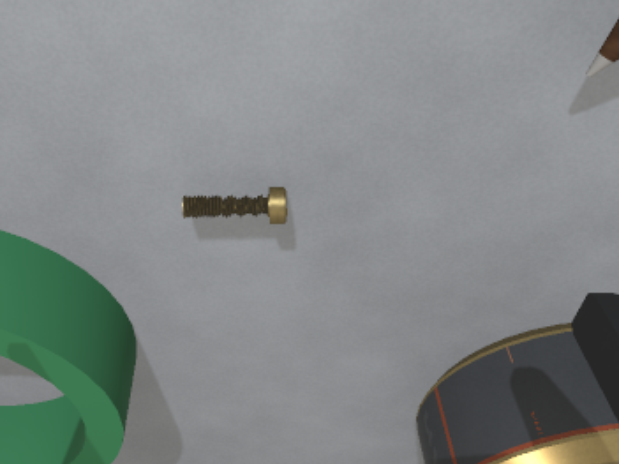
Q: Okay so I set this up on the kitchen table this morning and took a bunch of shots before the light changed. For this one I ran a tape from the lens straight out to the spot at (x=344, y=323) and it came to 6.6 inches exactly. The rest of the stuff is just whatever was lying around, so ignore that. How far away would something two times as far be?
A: 13.2 inches
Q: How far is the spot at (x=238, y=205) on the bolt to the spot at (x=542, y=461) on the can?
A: roughly 3.6 inches
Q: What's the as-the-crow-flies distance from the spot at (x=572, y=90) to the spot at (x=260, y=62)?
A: roughly 2.3 inches
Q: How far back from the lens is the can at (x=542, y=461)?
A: roughly 6 inches
